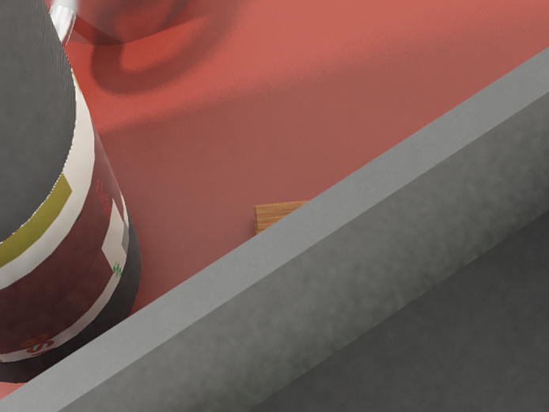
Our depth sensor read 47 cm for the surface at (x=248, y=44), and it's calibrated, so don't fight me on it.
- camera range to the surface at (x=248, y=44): 47 cm
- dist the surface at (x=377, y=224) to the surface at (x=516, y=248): 14.5 cm
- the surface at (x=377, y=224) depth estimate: 31 cm
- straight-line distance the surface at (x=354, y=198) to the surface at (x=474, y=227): 10.7 cm
